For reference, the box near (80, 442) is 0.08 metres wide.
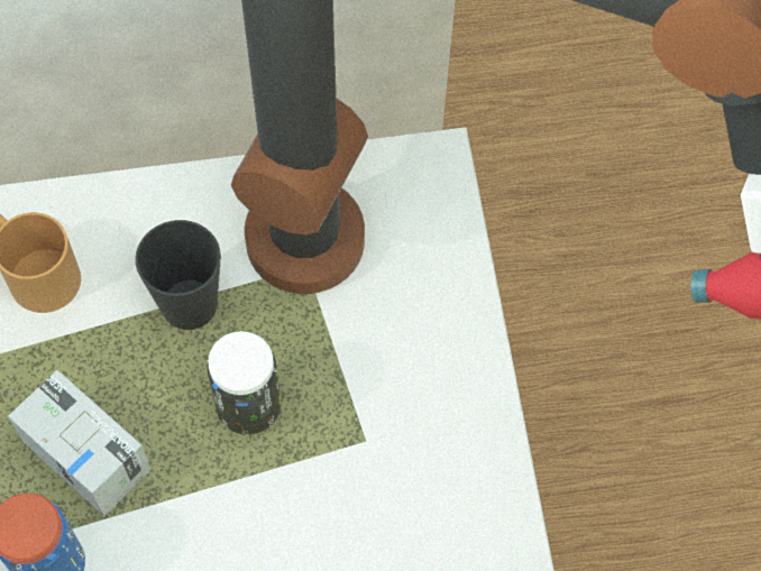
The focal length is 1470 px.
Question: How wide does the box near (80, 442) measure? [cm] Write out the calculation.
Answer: True size: about 8.0 cm (given)
Answer: 8.0 cm
